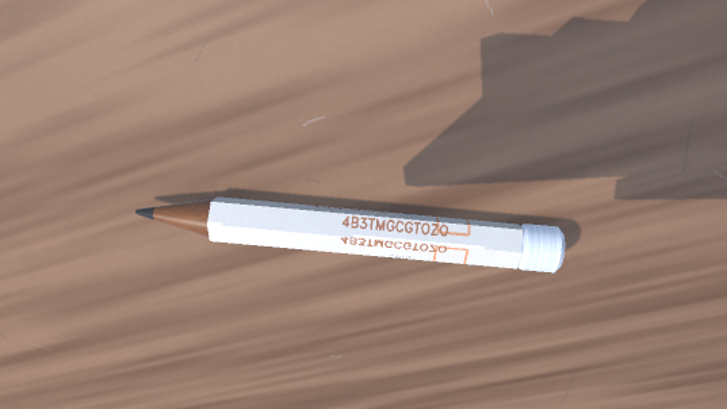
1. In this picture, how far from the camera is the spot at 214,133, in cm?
13.5 cm
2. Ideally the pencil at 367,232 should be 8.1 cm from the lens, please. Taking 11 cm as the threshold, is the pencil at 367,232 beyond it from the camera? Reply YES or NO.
YES
